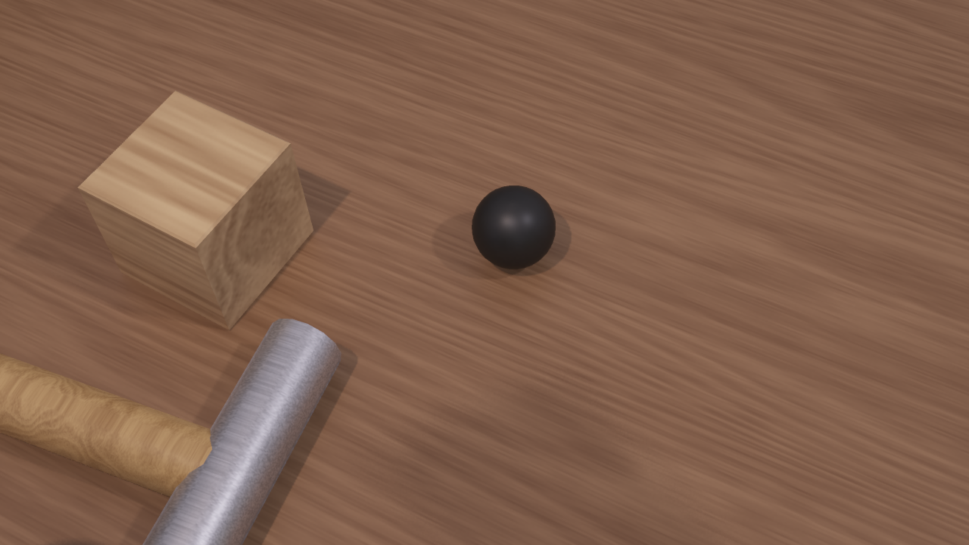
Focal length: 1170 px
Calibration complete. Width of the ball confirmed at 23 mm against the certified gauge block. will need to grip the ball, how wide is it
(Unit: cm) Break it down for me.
Physical size: about 2.3 cm (as stated)
There's nothing to calculate: the width is 2.3 cm.
